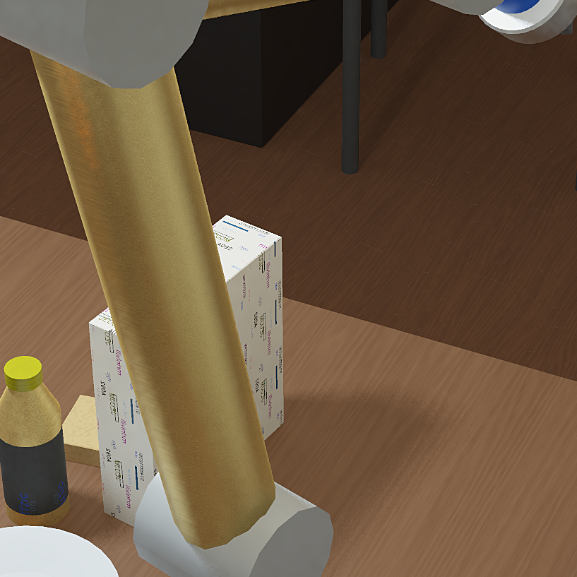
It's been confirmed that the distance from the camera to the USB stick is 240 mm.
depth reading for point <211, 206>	3200 mm
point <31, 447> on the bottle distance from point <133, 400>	101 mm
